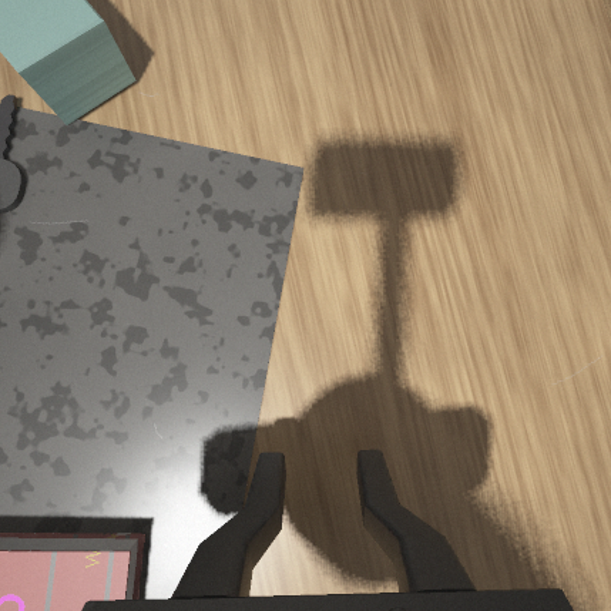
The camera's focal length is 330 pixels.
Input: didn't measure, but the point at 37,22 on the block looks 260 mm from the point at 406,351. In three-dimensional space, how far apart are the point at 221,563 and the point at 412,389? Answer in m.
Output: 0.1 m.
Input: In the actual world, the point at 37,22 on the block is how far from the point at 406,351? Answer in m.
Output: 0.192 m.
